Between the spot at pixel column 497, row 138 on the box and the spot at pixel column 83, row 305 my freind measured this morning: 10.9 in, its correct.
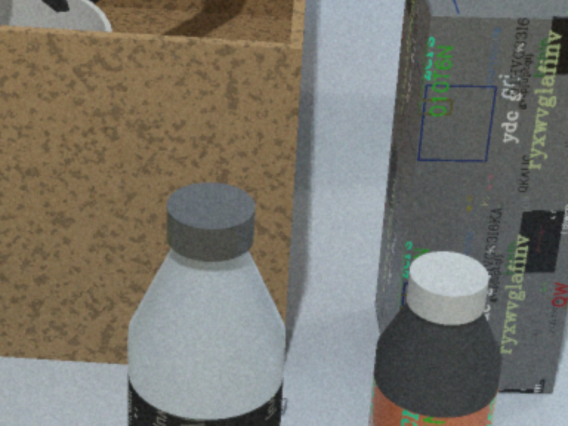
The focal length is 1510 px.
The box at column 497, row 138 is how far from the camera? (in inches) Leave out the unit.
33.5
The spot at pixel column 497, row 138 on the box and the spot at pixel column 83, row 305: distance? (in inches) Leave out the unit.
10.9
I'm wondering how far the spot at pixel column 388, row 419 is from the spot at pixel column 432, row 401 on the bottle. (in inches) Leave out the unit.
1.3
